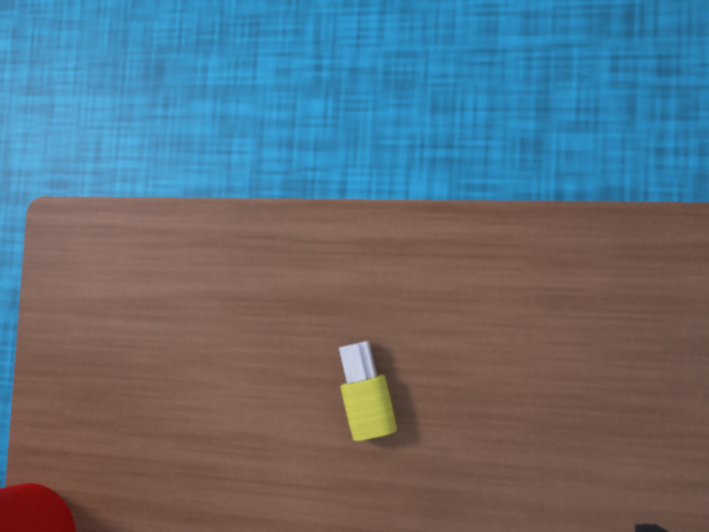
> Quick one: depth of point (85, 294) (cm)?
28.2 cm
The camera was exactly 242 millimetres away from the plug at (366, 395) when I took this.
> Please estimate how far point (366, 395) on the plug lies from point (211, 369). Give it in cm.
7.3 cm
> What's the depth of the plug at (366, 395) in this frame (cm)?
24.2 cm
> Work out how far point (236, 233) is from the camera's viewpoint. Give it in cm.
27.1 cm
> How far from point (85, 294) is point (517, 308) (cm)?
19.4 cm
